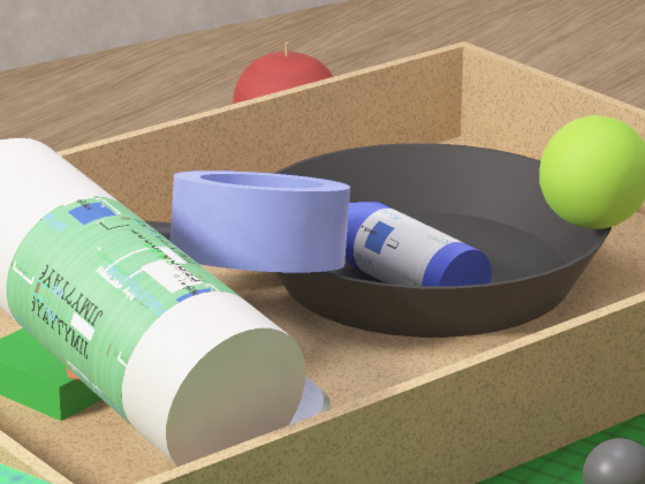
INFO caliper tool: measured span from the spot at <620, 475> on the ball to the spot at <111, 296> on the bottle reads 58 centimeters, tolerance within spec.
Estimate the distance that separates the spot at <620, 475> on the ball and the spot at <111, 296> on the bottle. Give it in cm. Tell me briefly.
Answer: According to the information above, 58 centimeters.
